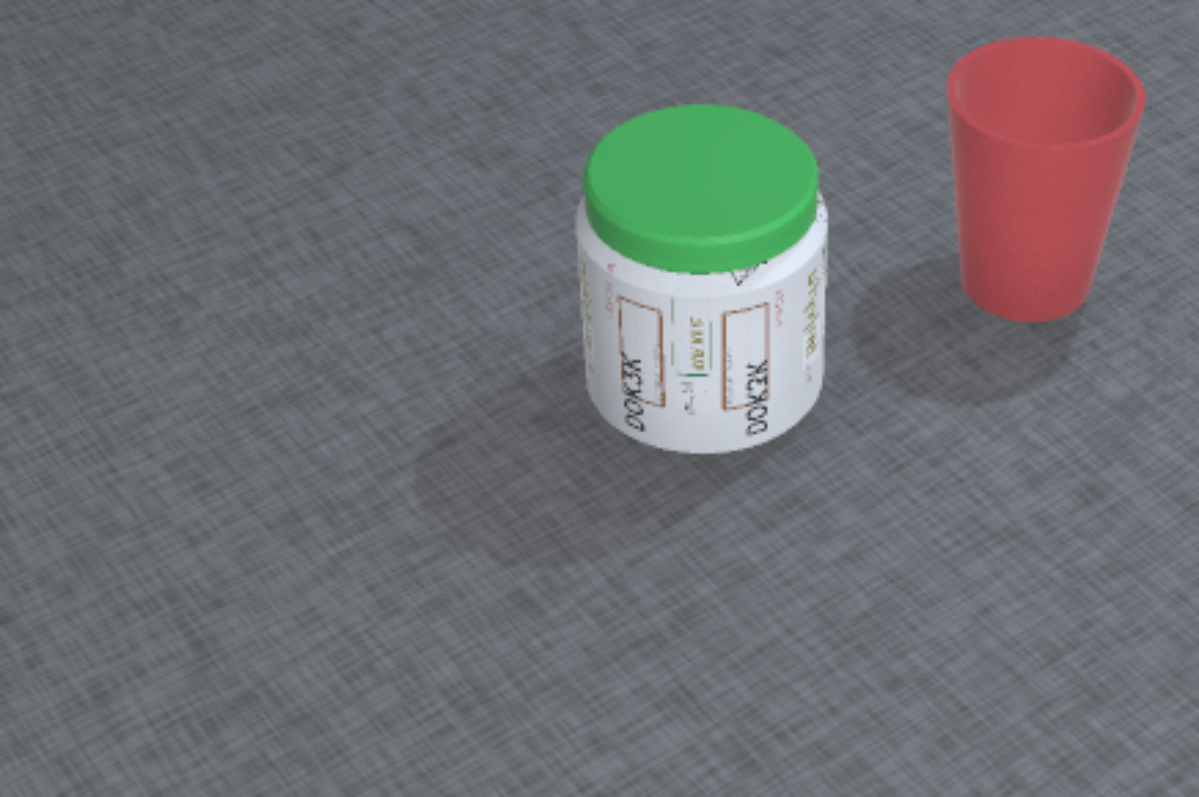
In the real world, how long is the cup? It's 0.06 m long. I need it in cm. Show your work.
True size = 6.0 cm (your figure)
Answer: 6.0 cm
